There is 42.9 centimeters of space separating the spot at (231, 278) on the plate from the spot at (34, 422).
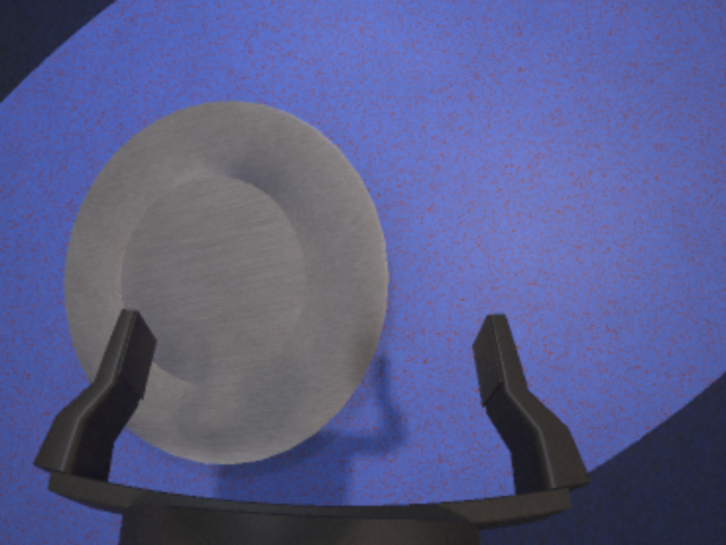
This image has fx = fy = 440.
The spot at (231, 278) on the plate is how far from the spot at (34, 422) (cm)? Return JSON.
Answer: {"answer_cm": 42.9}
